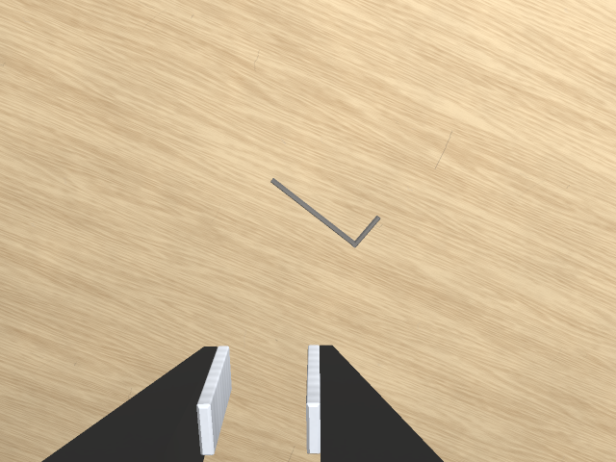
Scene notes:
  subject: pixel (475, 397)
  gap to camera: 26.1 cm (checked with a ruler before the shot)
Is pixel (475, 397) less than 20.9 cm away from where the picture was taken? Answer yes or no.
no

